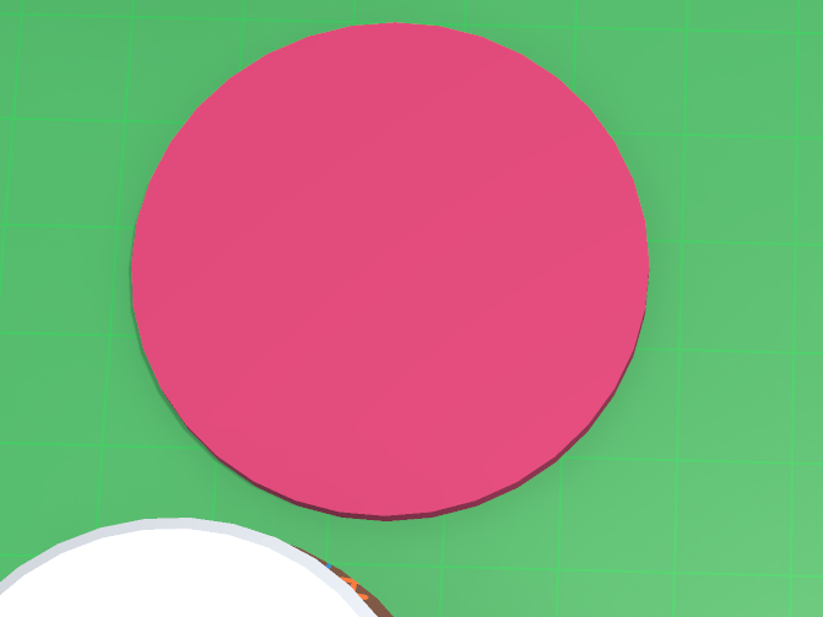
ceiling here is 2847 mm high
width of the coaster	90 mm
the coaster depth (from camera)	500 mm
